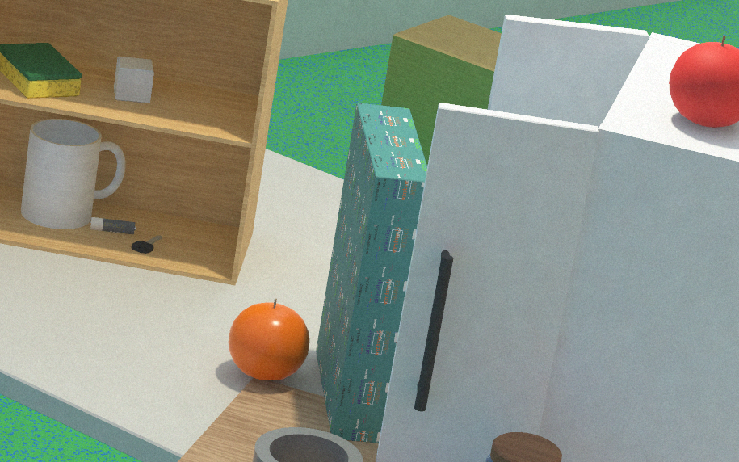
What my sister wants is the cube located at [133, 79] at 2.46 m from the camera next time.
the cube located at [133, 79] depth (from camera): 3.01 m
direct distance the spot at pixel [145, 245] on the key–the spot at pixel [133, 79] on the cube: 0.19 m
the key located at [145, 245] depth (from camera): 3.07 m
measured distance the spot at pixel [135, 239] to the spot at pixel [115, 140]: 0.13 m
